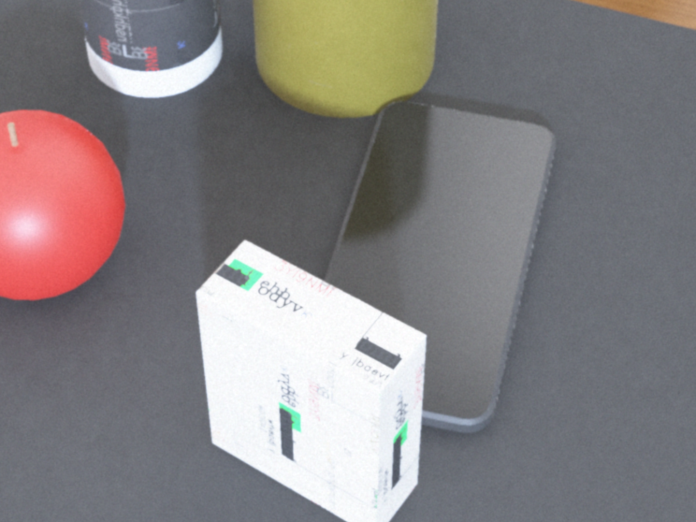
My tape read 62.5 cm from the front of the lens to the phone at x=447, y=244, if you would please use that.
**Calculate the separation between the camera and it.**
62.5 cm

